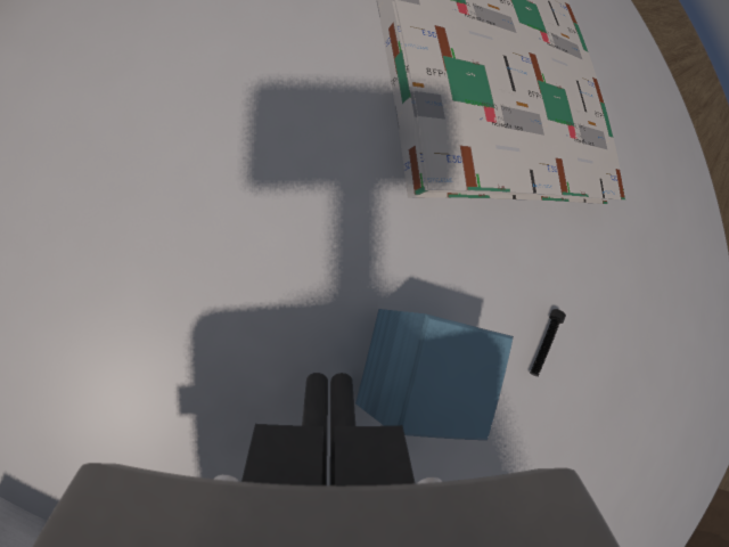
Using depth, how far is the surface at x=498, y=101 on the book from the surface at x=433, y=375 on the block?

11.6 cm

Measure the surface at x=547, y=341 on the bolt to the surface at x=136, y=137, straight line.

18.6 cm

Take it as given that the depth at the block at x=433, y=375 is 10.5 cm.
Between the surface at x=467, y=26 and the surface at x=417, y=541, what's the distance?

18.2 cm

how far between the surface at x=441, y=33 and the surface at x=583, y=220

12 cm

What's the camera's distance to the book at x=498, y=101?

14.7 cm

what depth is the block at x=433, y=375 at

10.5 cm

